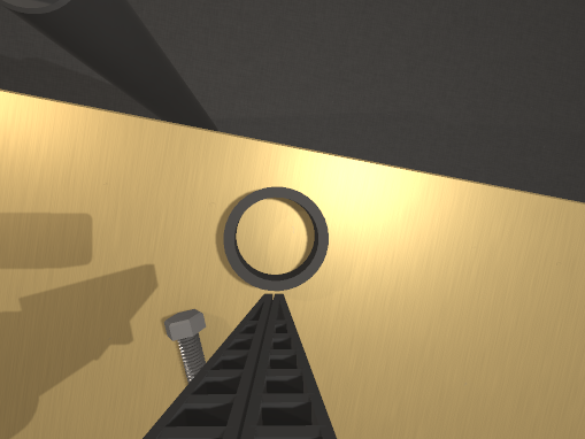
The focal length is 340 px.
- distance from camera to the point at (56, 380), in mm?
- 320 mm
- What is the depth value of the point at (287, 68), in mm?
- 1113 mm
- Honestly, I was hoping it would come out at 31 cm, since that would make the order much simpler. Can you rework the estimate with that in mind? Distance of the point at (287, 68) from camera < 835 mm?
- No
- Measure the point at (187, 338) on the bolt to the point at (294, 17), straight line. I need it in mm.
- 1110 mm
